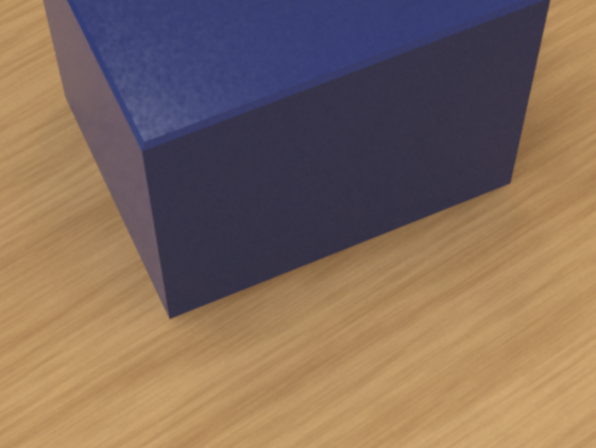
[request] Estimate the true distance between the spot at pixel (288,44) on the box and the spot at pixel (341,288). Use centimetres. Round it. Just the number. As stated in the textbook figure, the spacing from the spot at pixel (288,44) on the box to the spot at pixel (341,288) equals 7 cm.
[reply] 7
